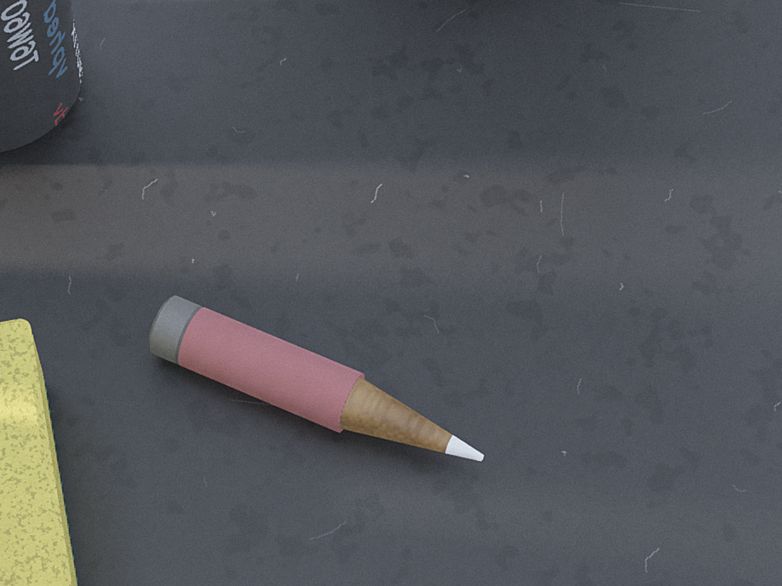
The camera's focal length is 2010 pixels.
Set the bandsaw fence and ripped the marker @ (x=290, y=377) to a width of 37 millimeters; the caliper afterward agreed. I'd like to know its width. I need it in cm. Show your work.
Physical span ≈ 3.7 cm (given)
Answer: 3.7 cm
